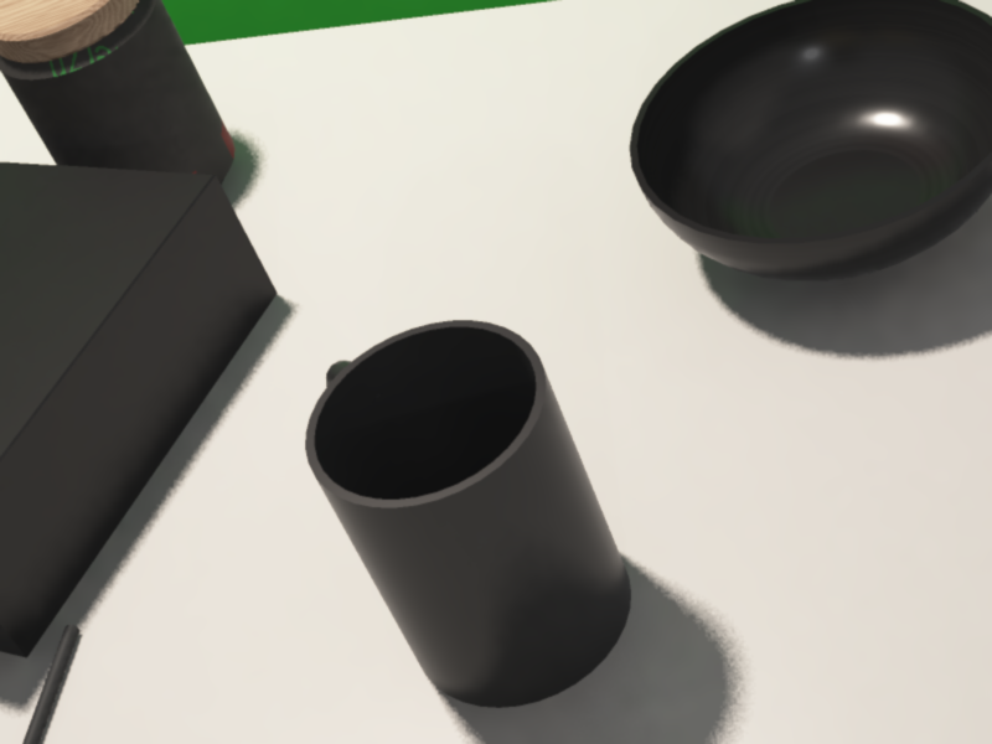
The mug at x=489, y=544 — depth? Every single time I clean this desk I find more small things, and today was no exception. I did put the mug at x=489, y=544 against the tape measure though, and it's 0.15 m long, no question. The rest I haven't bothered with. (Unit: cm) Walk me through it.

True span ~ 15.0 cm, as given
Endpoints: (394, 336), (541, 699)
Span in pixels = sqrt((541 - 394)**2 + (699 - 336)**2) = 392 px
Focal length ~ 1860 px
Distance = focal length * true span / span in pixels = 1860 * 15.0 / 392 = 71.2 cm
